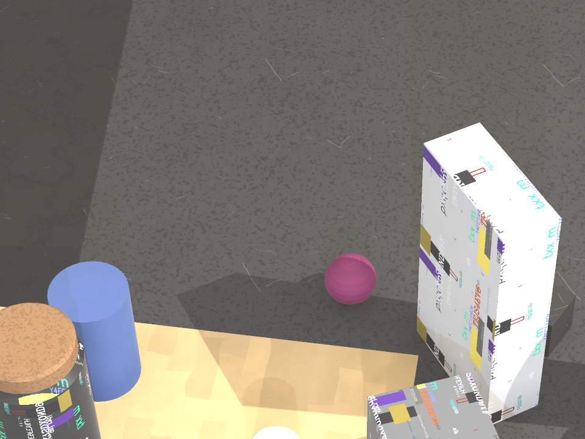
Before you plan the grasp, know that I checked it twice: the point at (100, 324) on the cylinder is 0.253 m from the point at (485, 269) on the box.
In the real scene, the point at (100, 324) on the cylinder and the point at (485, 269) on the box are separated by 0.253 m, point to point.
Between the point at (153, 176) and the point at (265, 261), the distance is 0.128 m.
